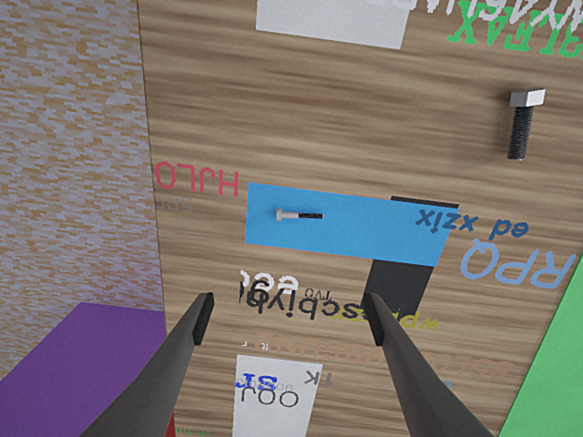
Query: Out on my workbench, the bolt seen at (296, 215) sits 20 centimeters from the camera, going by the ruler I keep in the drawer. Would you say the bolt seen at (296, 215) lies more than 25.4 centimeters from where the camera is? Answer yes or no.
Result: no
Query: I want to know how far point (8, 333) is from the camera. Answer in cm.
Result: 163.2
